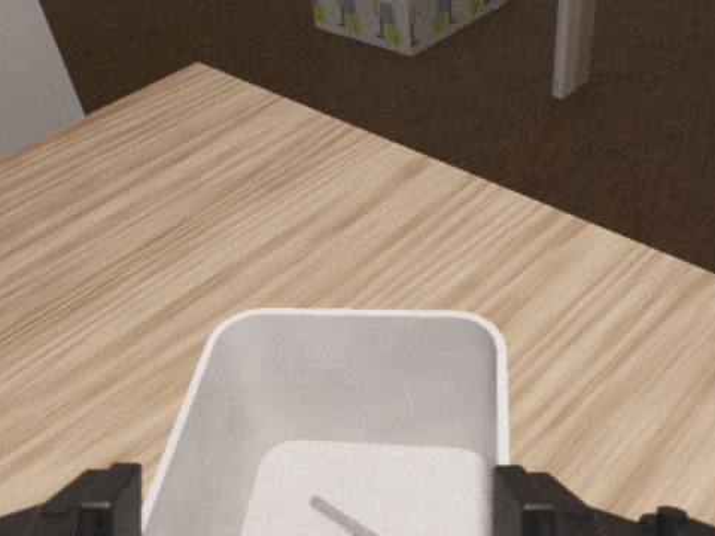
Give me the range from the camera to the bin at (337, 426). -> 27 cm.
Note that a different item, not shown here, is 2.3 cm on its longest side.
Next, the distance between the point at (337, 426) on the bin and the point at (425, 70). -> 215.2 cm.
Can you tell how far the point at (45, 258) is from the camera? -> 39.4 cm.
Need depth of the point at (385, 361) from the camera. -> 24.2 cm.
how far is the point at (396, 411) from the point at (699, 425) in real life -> 11.1 cm.
